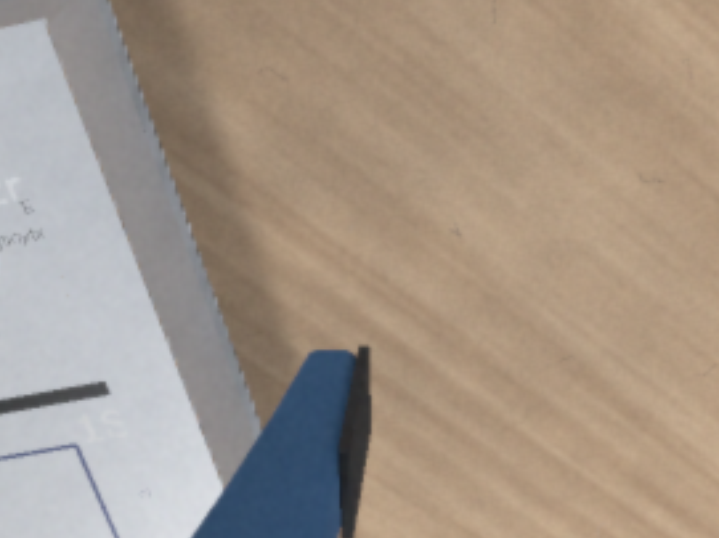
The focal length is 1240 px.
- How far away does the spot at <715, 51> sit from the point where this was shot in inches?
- 7.3 inches
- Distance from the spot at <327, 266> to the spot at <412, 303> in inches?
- 0.6 inches
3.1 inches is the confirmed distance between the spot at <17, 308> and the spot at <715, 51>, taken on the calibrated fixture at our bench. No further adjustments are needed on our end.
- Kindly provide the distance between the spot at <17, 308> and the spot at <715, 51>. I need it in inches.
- 3.1 inches
